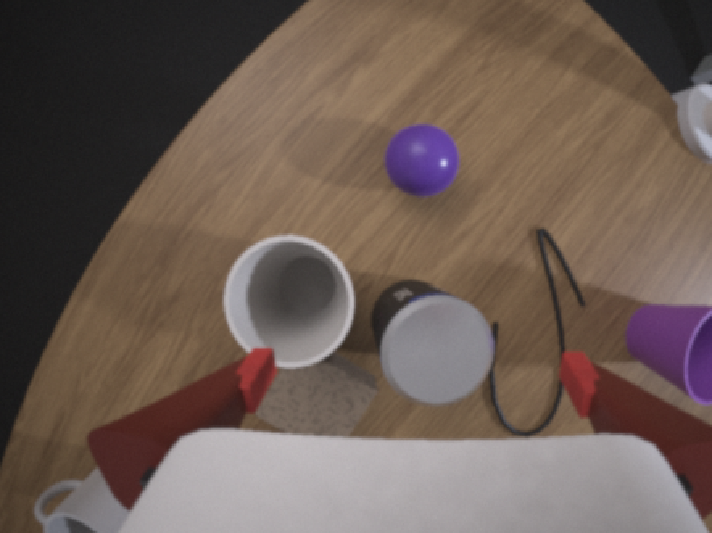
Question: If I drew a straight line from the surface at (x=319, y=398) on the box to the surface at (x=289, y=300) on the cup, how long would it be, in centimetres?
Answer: approximately 8.4 cm

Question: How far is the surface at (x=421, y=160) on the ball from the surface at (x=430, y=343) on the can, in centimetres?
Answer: approximately 13.2 cm

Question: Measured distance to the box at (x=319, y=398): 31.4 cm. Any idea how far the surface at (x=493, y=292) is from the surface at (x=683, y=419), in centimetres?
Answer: approximately 27.8 cm

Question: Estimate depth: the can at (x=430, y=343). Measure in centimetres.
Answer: approximately 23.2 cm

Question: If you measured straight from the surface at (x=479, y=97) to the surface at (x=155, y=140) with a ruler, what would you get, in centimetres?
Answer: approximately 120.8 cm

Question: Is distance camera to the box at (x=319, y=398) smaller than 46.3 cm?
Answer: yes

